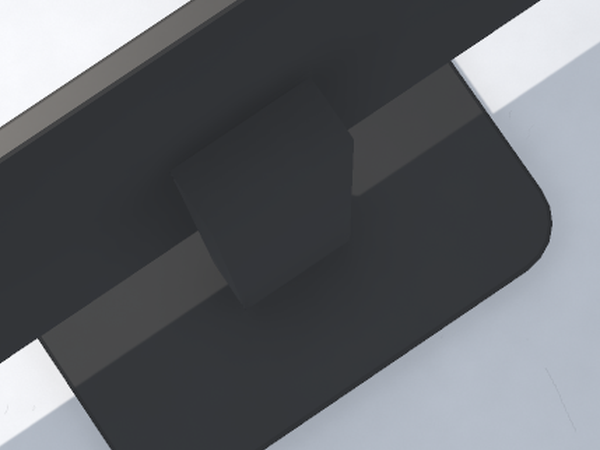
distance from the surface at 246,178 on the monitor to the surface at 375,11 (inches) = 2.7
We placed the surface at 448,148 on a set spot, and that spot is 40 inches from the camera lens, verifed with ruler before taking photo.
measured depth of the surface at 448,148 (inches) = 40
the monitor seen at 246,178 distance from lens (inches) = 29.2
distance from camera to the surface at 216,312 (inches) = 39.7
